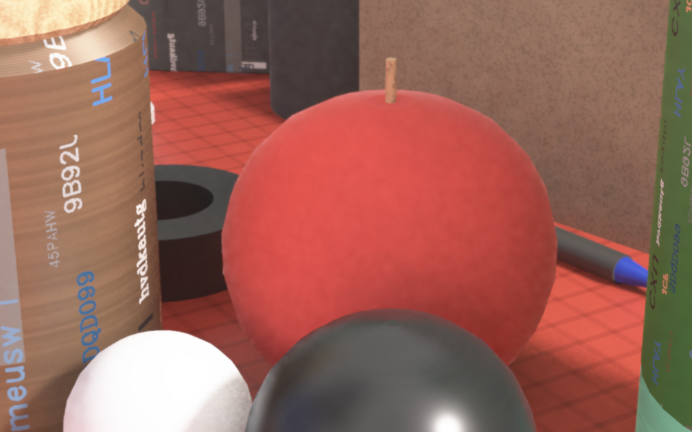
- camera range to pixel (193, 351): 29.9 centimetres
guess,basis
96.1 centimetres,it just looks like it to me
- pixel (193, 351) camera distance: 29.9 centimetres
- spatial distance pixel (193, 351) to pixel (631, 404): 11.7 centimetres
